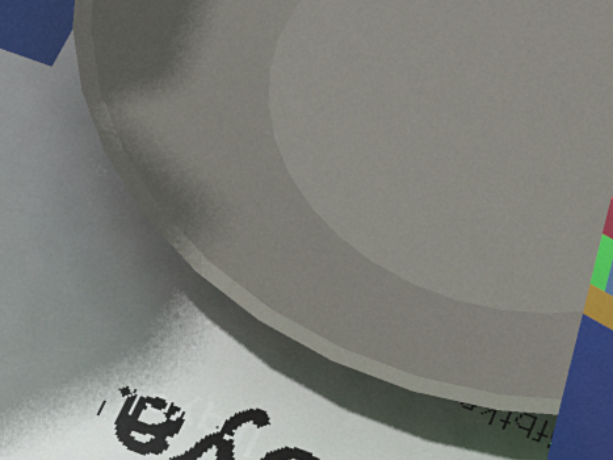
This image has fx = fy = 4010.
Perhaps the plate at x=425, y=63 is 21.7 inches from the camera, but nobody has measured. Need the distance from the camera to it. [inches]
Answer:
~27.3 inches
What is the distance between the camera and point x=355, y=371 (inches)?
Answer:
~25.9 inches
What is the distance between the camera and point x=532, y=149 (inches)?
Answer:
~26.9 inches
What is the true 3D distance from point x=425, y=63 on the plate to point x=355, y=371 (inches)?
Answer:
~2.5 inches
